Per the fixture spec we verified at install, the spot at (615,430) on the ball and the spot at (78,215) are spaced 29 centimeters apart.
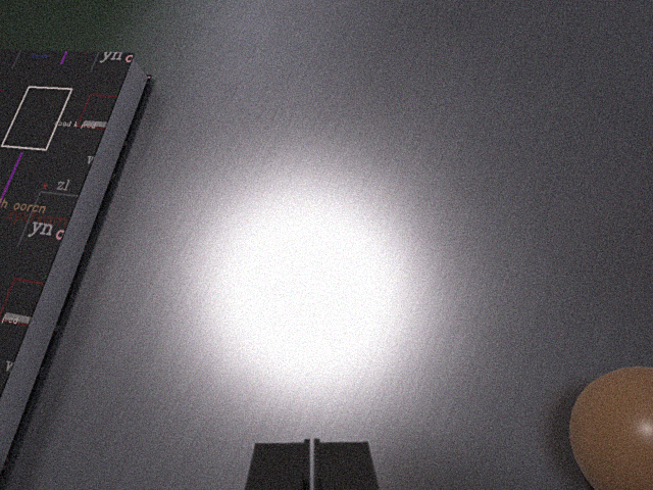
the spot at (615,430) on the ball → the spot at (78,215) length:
29 centimeters.
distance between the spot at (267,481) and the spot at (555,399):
16.9 centimeters.
